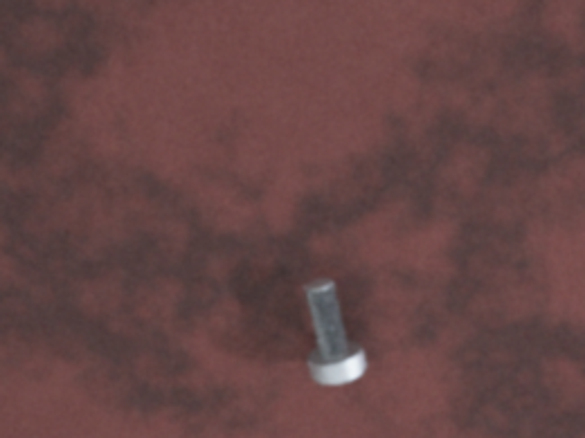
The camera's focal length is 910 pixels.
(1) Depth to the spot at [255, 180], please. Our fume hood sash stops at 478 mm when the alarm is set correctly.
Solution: ~244 mm
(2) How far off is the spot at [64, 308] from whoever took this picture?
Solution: ~257 mm
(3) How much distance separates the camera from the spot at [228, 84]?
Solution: ~237 mm
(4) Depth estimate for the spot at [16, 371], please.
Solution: ~263 mm
